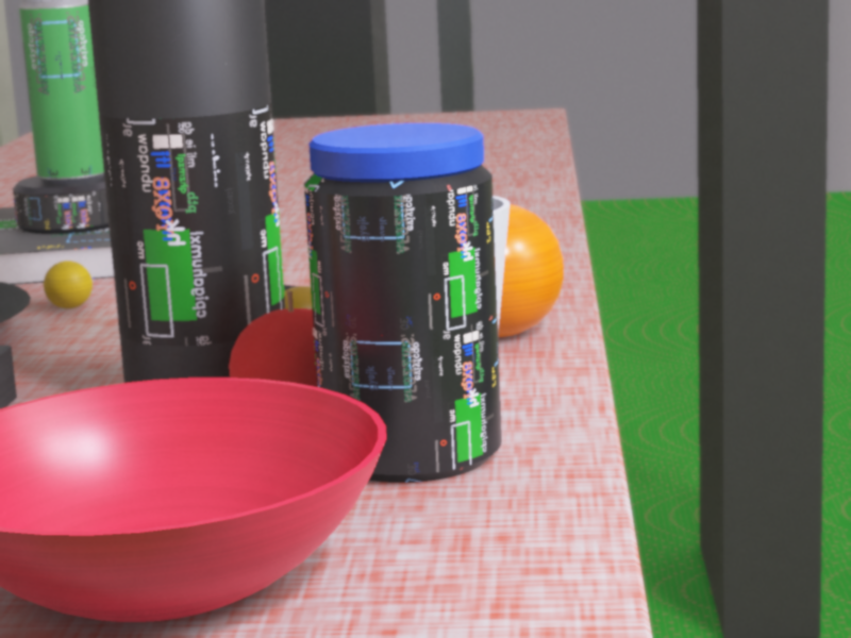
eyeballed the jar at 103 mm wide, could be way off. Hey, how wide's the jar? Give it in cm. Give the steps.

Depth ≈ 74.5 cm
Edges: (312, 309), (496, 297)
Size in pixels = sqrt((496 - 312)^2 + (309 - 297)^2) = 184 px
Focal length ≈ 1660 px
Actual size = depth * size in pixels / focal length = 74.5 * 184 / 1660 = 8.3 cm
